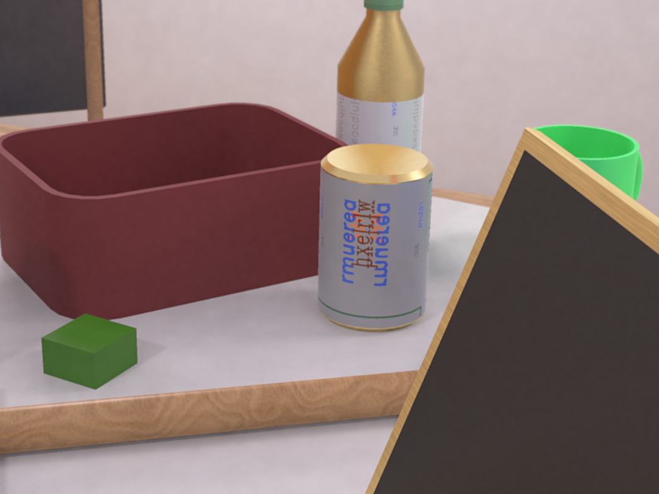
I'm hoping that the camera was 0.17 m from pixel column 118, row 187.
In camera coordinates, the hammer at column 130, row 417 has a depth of 0.701 m.
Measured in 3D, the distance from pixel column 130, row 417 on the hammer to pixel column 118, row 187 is 0.348 m.
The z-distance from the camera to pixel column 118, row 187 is 1.015 m.
